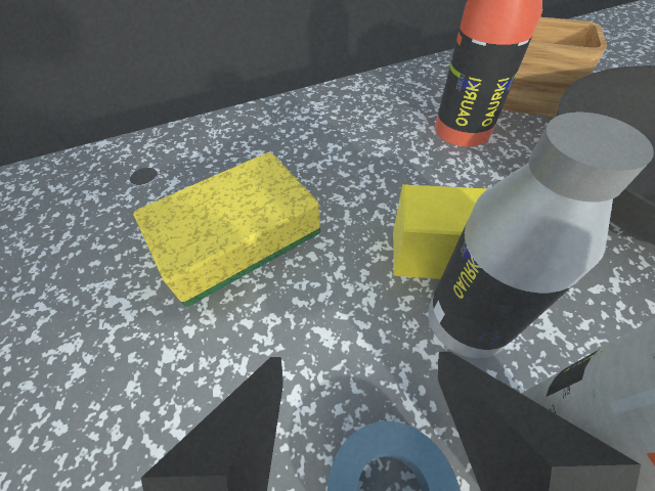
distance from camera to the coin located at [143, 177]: 30 cm
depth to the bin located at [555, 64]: 31 cm
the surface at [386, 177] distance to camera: 30 cm
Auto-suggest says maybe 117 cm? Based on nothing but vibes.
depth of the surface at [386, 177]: 30 cm
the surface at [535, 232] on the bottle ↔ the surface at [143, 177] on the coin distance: 31 cm
